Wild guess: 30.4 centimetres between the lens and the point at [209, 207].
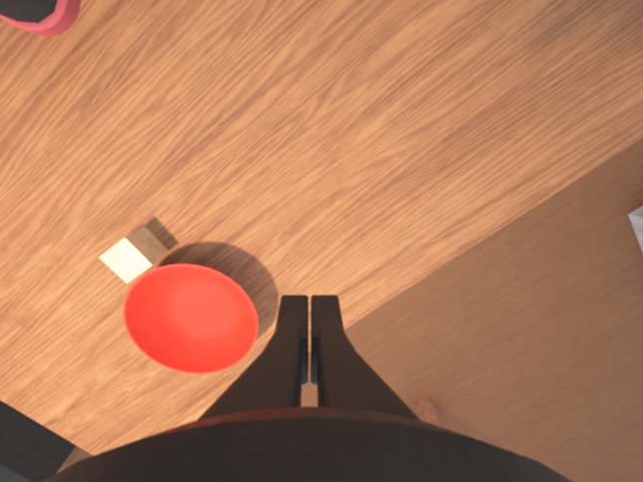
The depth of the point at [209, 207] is 37.2 centimetres.
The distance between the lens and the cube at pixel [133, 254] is 34 centimetres.
